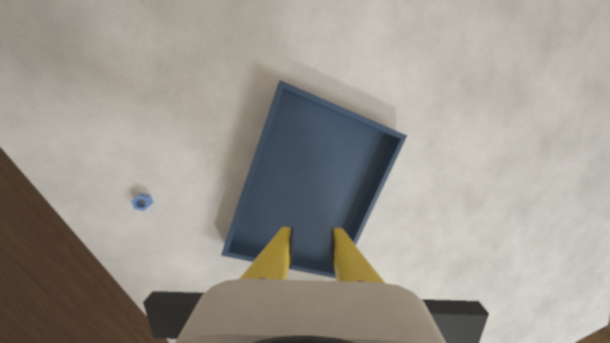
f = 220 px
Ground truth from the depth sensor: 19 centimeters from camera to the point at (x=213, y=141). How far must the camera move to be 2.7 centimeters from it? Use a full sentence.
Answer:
That comes to 16.3 centimeters.
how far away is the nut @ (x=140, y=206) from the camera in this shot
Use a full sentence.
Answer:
The nut @ (x=140, y=206) has a depth from the camera of 18.9 centimeters.
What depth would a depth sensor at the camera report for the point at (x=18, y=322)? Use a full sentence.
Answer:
The scene depth at the point at (x=18, y=322) is 110.5 centimeters.
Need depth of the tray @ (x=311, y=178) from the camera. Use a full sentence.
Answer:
The camera is separated from the tray @ (x=311, y=178) by 21.3 centimeters.
